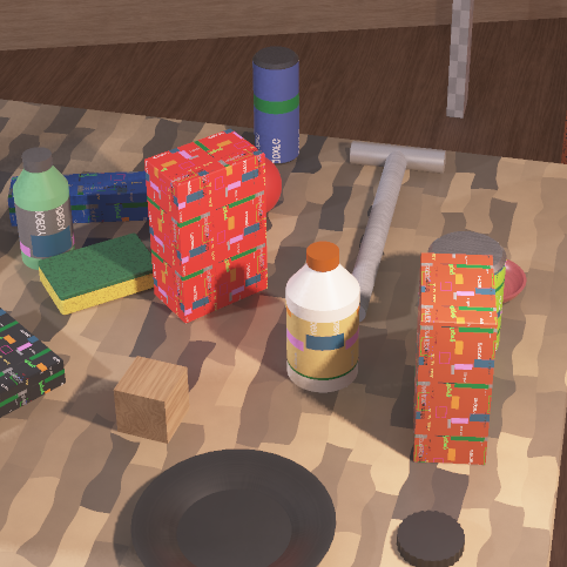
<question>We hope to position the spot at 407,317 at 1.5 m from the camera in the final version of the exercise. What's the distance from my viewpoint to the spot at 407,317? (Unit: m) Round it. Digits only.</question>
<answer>1.4</answer>
